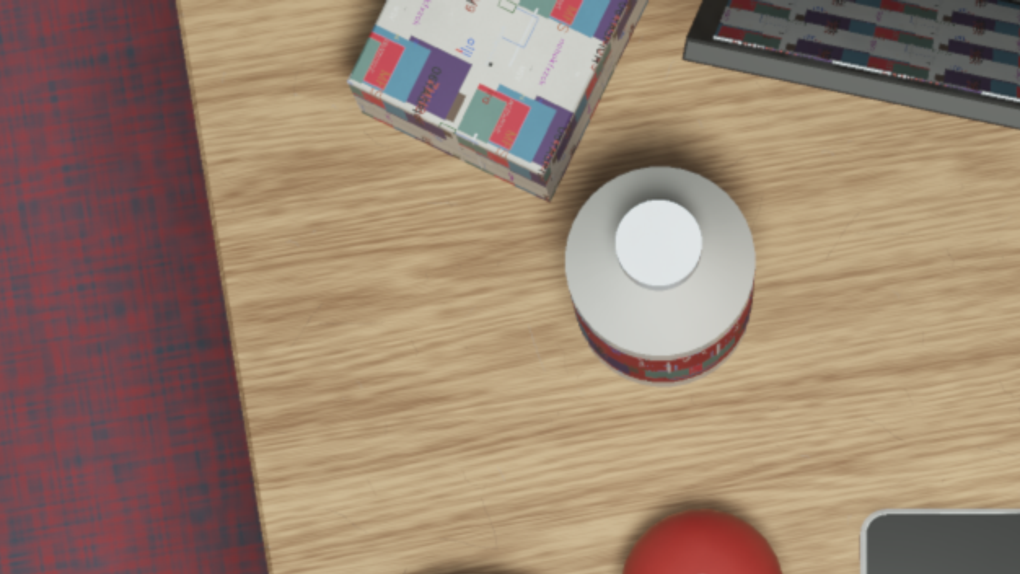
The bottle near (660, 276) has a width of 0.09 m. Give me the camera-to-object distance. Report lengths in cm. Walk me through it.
Real size = 9.0 cm (as stated)
Edge pixels: (567, 276), (753, 276)
Size in pixels = 753 - 567 = 186 px
Focal length ≈ 3930 px
Distance from the camera = focal length × real size / size in pixels = 3930 × 9.0 / 186 = 190.2 cm
